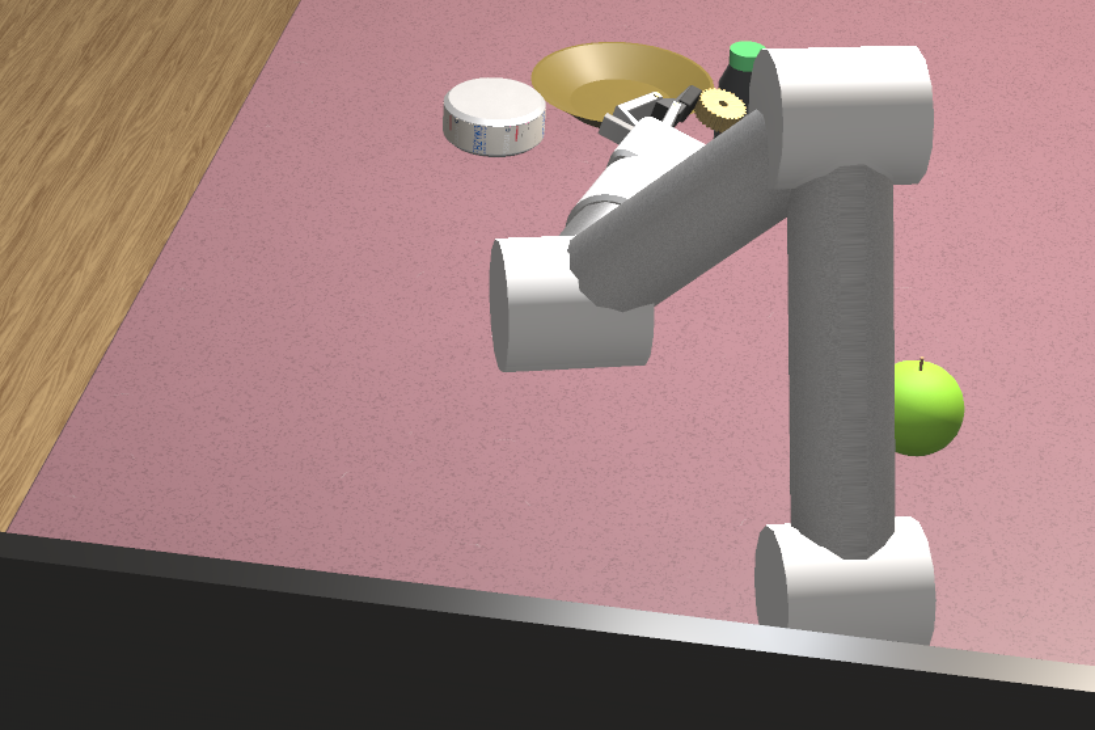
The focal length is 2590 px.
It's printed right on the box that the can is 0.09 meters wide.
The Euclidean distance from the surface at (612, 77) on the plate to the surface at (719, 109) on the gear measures 0.58 meters.
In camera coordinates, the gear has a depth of 1.89 meters.
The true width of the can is 0.09 meters.
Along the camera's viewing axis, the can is 2.3 meters out.
